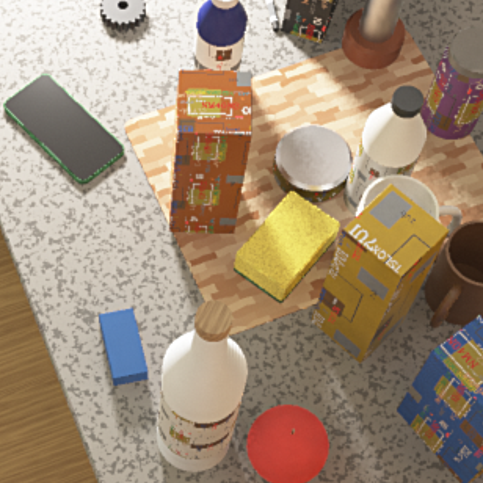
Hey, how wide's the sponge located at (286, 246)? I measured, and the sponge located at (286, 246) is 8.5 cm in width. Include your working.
Physical span = 8.5 cm (given)
So the width is 8.5 cm.
